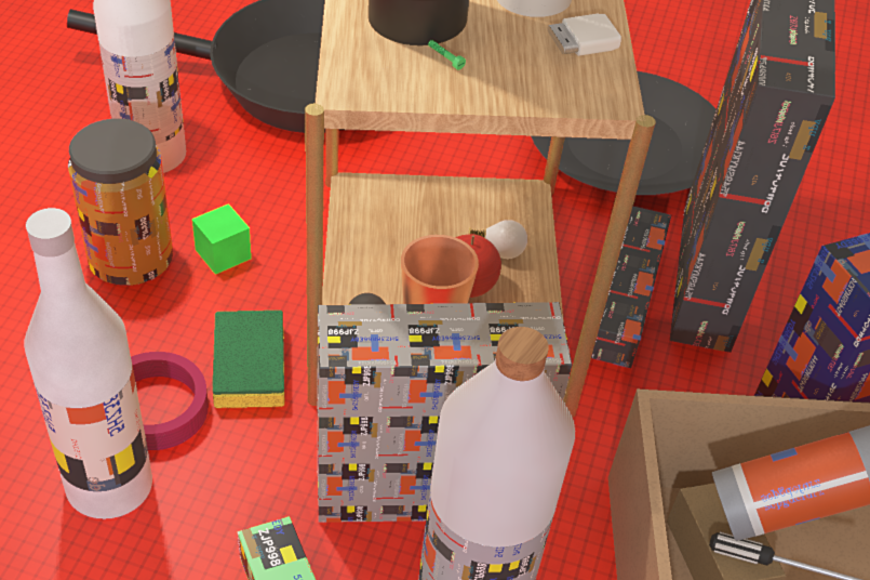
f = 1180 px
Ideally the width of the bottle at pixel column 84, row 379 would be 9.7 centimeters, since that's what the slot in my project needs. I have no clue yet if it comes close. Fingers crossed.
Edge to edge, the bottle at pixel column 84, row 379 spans 7.3 centimeters.
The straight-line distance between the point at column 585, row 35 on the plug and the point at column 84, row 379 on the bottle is 44.6 centimeters.
